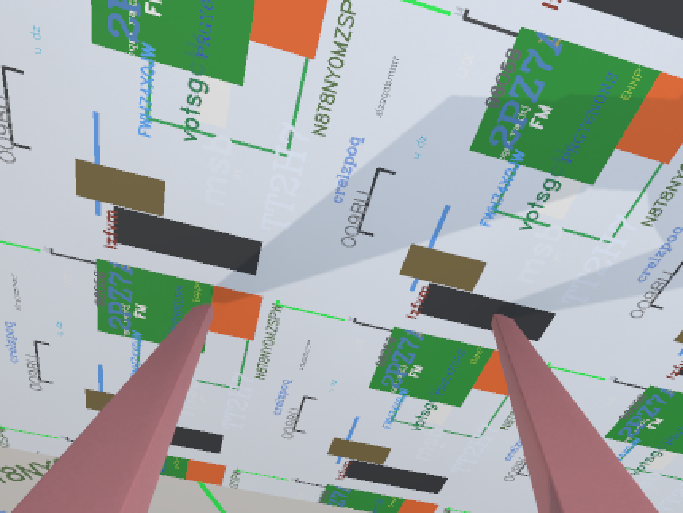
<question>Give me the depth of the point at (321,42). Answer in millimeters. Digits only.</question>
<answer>95</answer>
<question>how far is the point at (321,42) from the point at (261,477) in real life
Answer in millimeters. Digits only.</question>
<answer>141</answer>
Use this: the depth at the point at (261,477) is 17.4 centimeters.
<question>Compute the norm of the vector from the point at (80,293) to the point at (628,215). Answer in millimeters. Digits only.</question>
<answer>132</answer>
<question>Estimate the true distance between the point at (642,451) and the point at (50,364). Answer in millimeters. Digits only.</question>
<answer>179</answer>
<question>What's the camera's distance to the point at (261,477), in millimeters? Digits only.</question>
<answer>174</answer>
